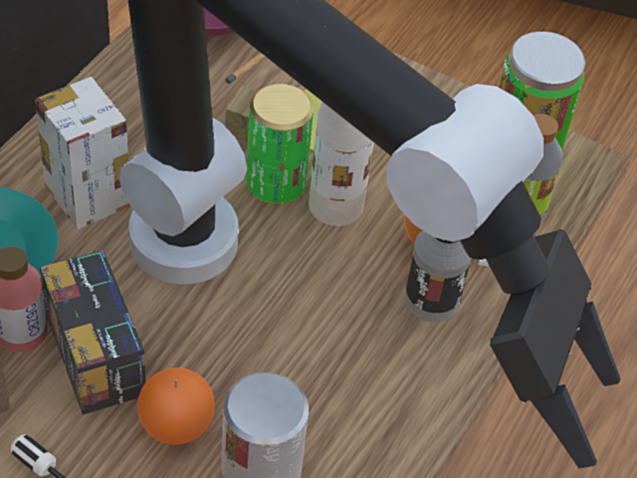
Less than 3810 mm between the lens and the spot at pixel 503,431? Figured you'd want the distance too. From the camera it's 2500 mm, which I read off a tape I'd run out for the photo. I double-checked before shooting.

Yes

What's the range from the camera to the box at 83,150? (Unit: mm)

The camera is 1444 mm from the box at 83,150.

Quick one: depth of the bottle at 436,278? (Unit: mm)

1427 mm from the camera.

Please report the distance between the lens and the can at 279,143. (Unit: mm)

That's 1494 mm.

